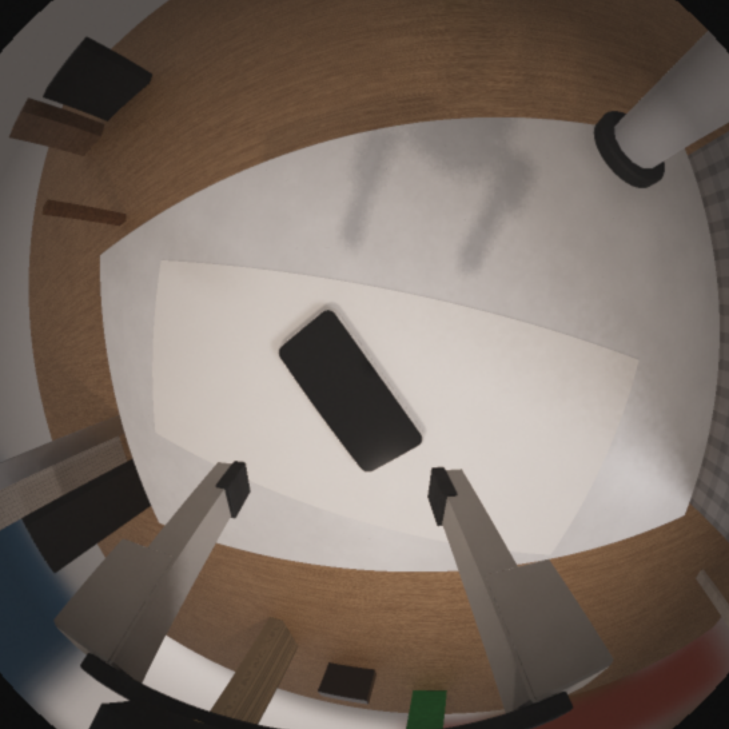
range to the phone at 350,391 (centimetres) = 27.3
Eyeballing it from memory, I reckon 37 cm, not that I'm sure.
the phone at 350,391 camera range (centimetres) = 27.3
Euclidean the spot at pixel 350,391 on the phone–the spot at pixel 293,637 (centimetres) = 269.9
